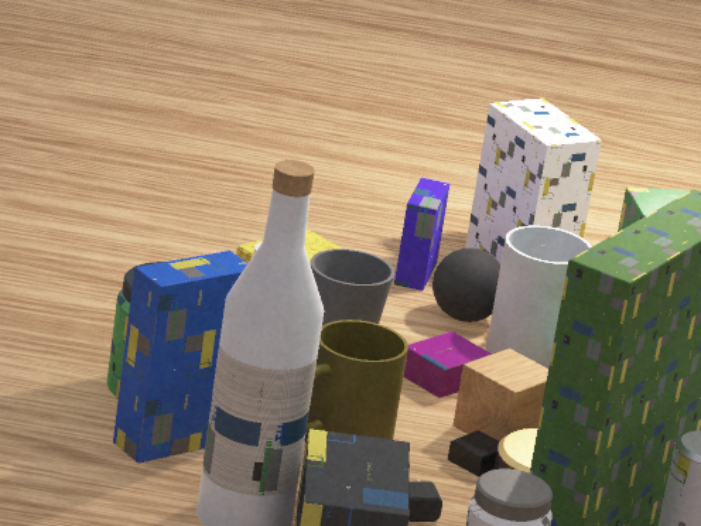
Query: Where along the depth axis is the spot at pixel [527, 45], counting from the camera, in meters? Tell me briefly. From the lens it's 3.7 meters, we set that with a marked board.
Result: Depth: 3.7 meters.
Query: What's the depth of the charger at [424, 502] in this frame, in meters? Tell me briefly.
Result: 2.67 meters.
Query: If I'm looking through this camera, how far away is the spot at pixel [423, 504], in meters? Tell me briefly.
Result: 2.67 meters.
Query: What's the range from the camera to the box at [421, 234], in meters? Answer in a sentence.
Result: It's 3.06 meters away.
